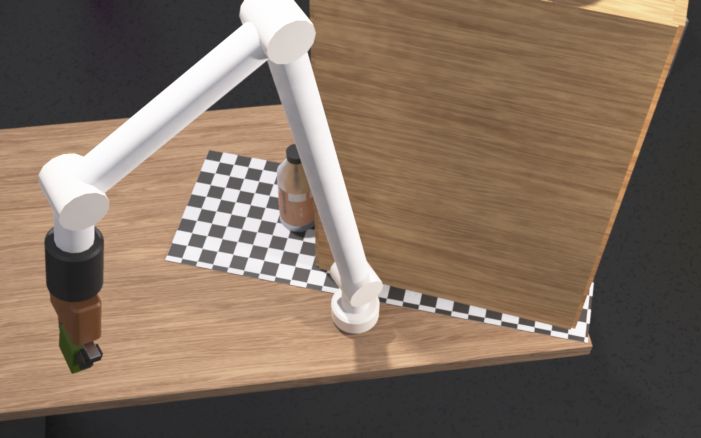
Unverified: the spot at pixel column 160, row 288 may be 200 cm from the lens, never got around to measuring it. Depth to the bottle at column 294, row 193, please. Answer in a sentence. It's roughly 161 cm from the lens.
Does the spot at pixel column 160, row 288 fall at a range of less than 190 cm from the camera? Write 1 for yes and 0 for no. 1
